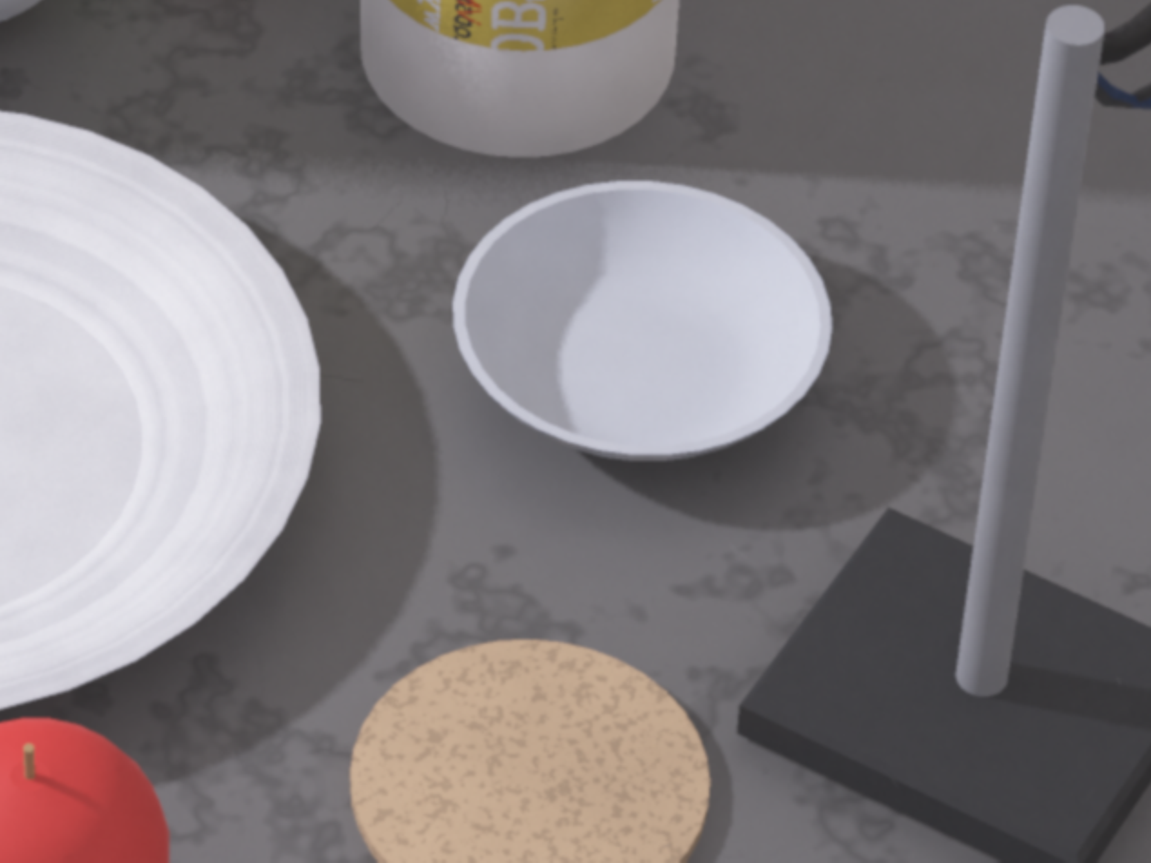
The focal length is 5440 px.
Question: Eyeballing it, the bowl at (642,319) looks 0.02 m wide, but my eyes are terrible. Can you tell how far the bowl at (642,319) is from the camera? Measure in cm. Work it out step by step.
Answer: Real span ~ 9.8 cm
Endpoints: (454, 320), (829, 320)
Apparent span = 829 - 454 = 375 px
Distance from the camera = focal length * real span / apparent span = 5440 * 9.8 / 375 = 142.2 cm
